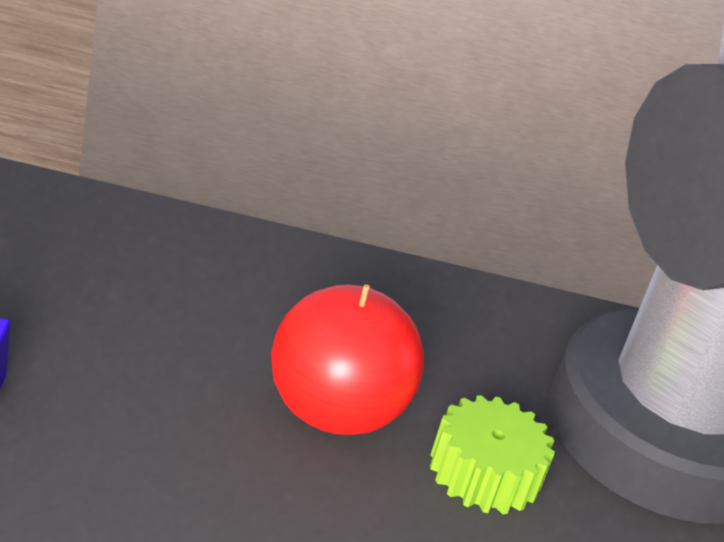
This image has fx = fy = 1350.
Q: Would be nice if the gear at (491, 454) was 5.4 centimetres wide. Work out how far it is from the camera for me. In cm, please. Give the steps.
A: True size ≈ 5.0 cm
Endpoints: (436, 436), (546, 472)
Size in pixels = √((546 - 436)² + (472 - 436)²) = 116 px
Distance from the camera = focal length · true size / size in pixels = 1350 · 5.0 / 116 = 58.2 cm
